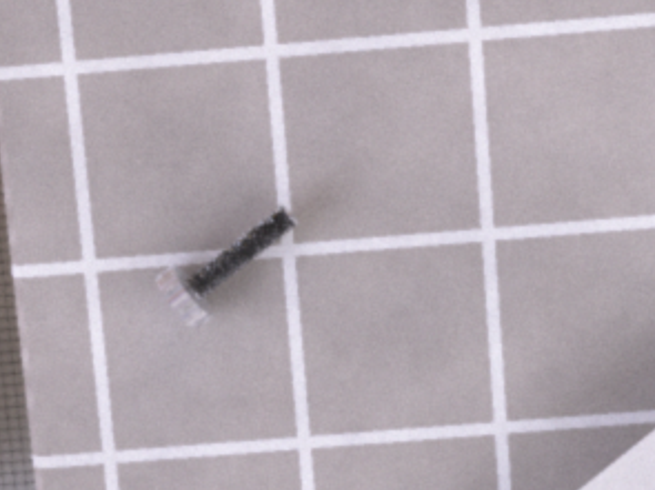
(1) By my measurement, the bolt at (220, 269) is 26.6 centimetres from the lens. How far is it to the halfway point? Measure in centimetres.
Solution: 13.3 centimetres
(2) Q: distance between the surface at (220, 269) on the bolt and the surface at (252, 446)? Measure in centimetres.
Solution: ~3.6 centimetres
